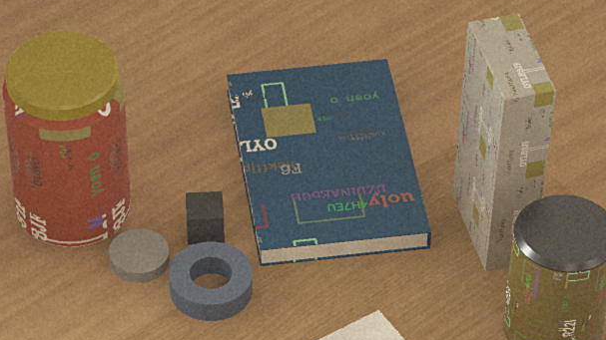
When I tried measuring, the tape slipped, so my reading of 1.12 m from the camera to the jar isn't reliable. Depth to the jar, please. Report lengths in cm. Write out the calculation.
Real size ≈ 16.7 cm
Edges: (60, 31), (72, 246)
Size in pixels = √((72 - 60)² + (246 - 31)²) = 215 px
Focal length ≈ 2460 px
Distance from the camera = focal length · real size / size in pixels = 2460 · 16.7 / 215 = 191.1 cm
